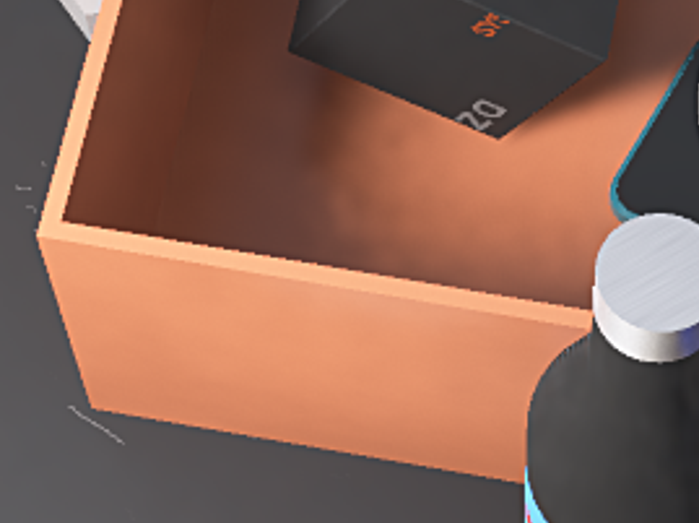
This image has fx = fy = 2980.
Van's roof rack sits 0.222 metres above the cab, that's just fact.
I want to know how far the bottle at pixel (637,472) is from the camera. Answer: The camera is 0.732 metres from the bottle at pixel (637,472).
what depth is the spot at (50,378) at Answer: 0.928 metres.
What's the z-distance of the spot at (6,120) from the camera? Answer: Estimated at 0.968 metres.
